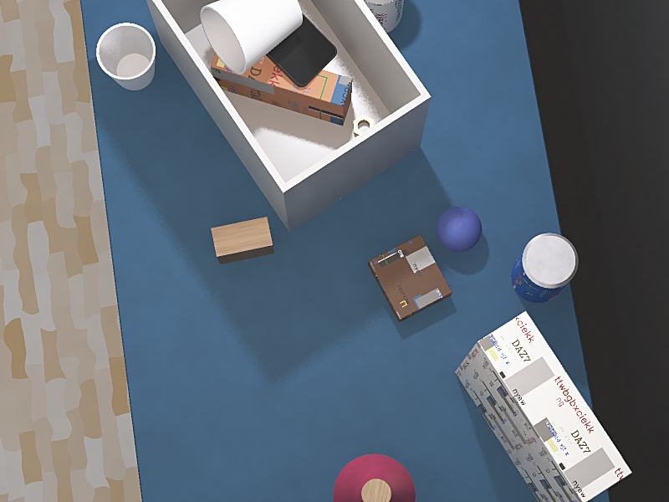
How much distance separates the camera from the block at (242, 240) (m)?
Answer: 1.81 meters
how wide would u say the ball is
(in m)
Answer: 0.05 meters
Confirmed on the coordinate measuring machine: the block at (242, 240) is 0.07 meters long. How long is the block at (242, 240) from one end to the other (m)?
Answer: 0.07 meters
